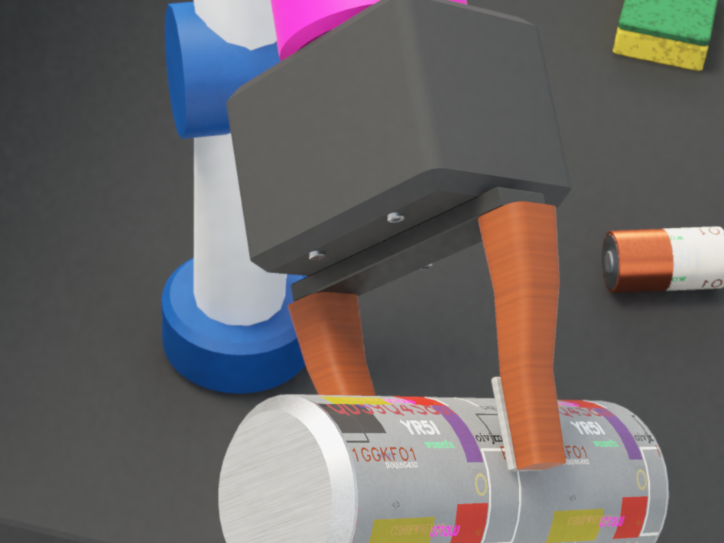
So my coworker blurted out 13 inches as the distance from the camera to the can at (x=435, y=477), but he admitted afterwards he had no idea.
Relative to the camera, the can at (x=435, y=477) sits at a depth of 17 inches.
